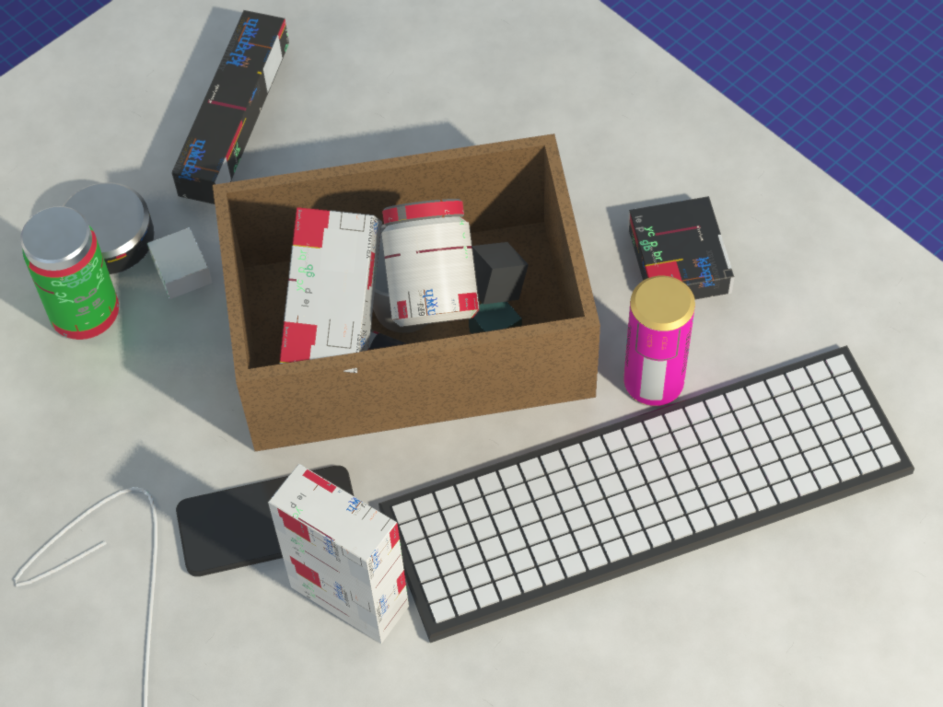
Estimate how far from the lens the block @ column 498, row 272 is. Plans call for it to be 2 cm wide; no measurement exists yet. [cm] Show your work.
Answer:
True span ≈ 4.5 cm
Edges: (475, 275), (527, 269)
Apparent span = √((527 - 475)² + (275 - 269)²) = 52 px
Focal length ≈ 1890 px
Depth = focal length · true span / apparent span = 1890 · 4.5 / 52 = 163.6 cm
